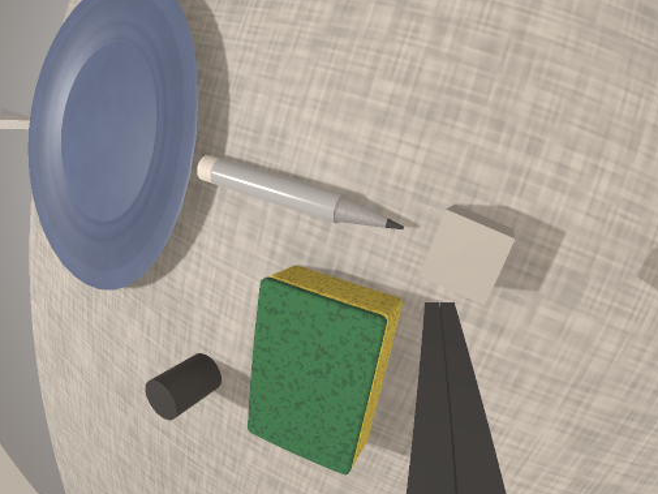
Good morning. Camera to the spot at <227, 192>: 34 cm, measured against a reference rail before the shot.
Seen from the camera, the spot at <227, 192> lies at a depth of 34 cm.
